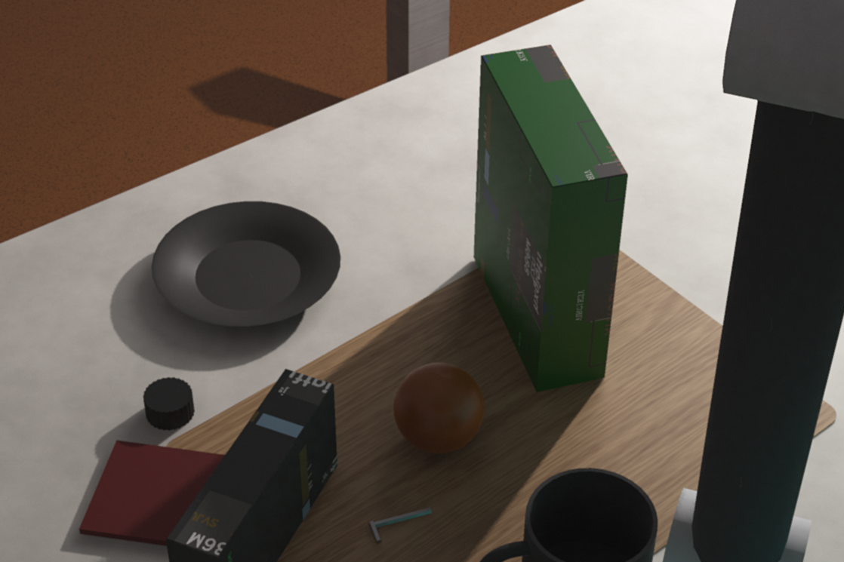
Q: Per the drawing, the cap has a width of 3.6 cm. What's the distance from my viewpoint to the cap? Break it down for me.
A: Real span ≈ 3.6 cm (as stated)
Edges: (144, 407), (193, 400)
Span in pixels = √((193 - 144)² + (407 - 400)²) = 49 px
Focal length ≈ 1680 px
Depth = focal length × real span / span in pixels = 1680 × 3.6 / 49 = 123.4 cm
